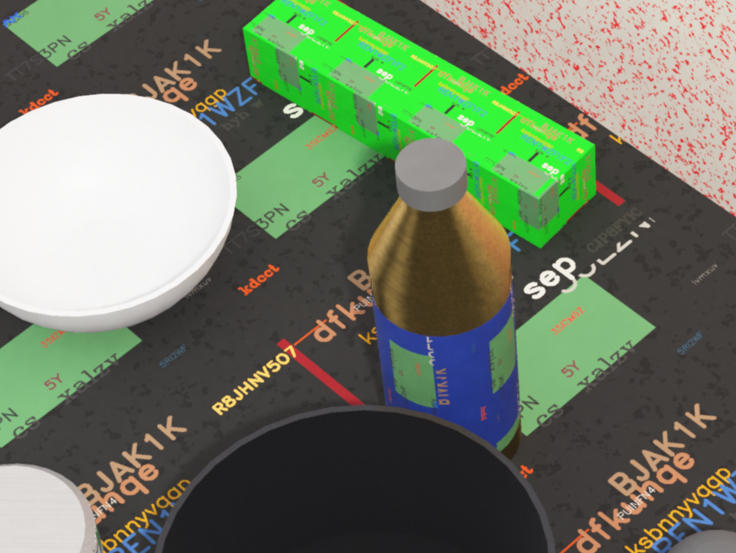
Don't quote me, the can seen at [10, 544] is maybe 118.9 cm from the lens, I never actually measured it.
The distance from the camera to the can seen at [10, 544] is 117.5 cm.
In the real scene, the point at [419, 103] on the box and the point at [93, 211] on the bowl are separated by 17.7 cm, point to point.
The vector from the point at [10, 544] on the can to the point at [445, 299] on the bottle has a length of 23.3 cm.
